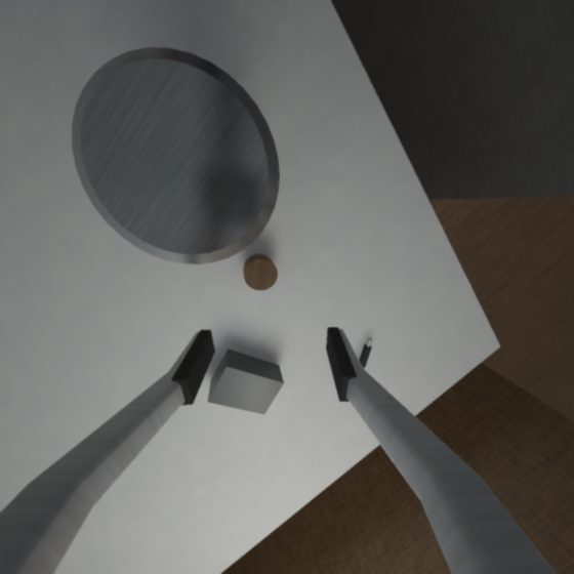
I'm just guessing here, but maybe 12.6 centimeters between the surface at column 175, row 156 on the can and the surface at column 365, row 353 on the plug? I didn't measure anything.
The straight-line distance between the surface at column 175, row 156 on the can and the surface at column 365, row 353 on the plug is 26.5 centimeters.
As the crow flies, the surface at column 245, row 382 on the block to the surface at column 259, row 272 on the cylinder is 11.2 centimeters.
